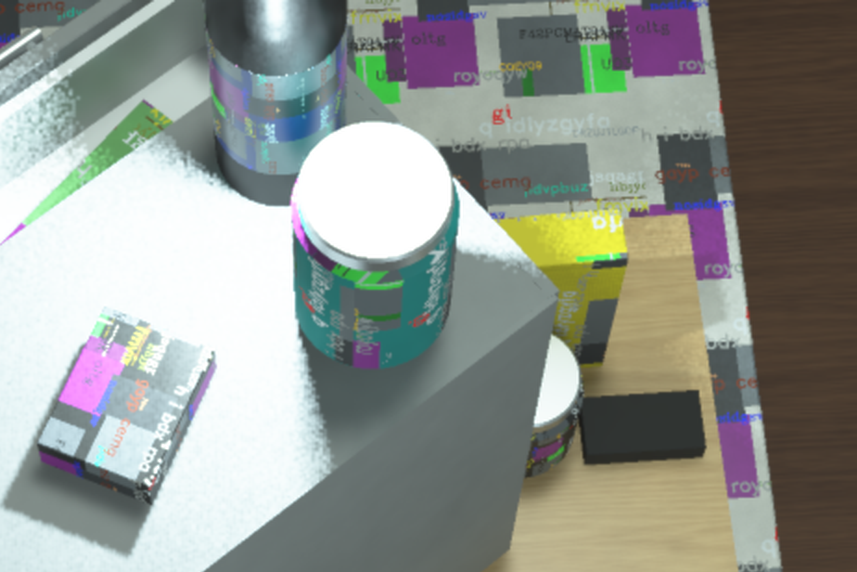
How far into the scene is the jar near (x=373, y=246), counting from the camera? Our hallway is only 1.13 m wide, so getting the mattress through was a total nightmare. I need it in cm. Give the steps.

Real span ≈ 8.5 cm
Edge pixels: (294, 246), (455, 246)
Apparent span = 455 − 294 = 161 px
Focal length ≈ 2610 px
Depth = focal length × real span ÷ apparent span = 2610 × 8.5 ÷ 161 = 137.8 cm
